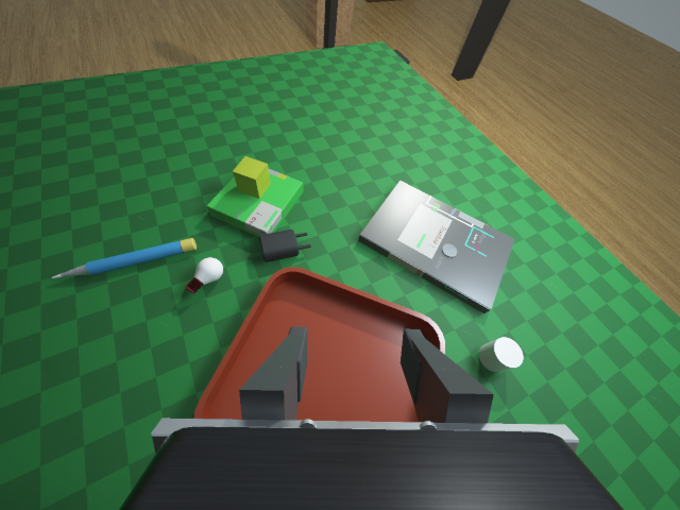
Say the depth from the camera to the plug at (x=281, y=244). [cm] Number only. 33.6
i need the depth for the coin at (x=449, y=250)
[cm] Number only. 36.8
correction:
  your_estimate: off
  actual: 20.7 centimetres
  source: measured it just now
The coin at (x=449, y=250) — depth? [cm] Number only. 20.7
